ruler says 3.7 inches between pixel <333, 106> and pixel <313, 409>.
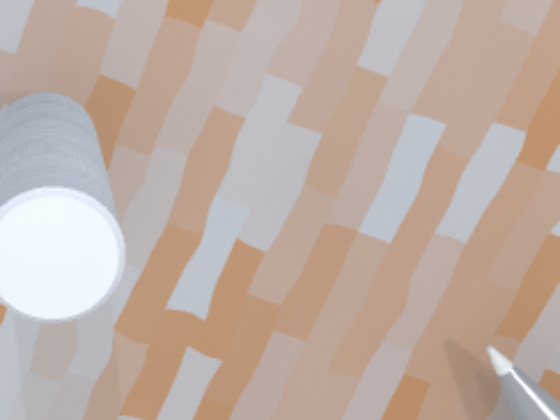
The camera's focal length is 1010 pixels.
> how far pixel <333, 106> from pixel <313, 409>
According to the information above, 3.7 inches.
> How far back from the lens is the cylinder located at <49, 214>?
7.2 inches.
